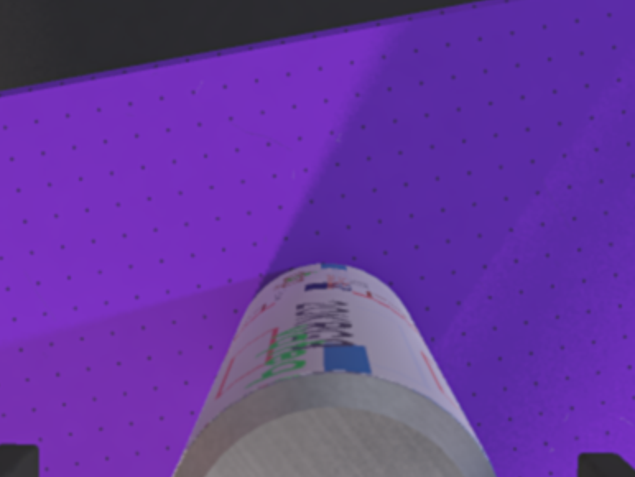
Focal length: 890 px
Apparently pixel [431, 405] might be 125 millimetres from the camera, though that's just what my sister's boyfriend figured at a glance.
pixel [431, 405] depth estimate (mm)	132
